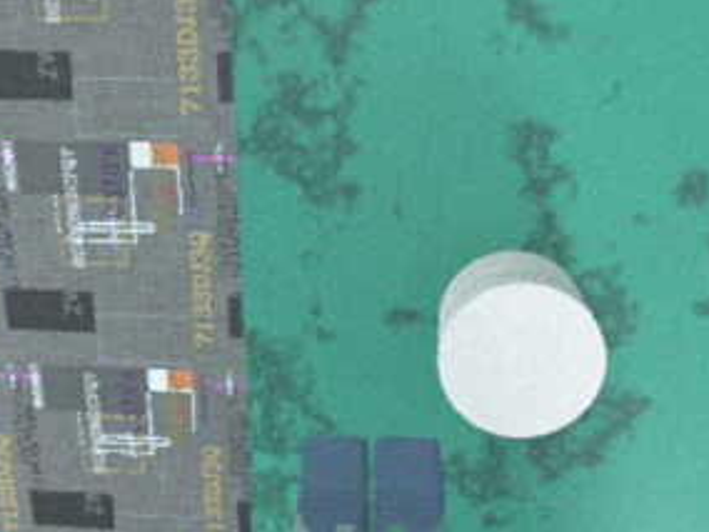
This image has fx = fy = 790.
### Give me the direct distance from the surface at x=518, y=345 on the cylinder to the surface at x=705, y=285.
71 mm.

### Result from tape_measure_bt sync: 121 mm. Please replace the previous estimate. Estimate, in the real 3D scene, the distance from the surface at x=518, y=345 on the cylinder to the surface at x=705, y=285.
121 mm.

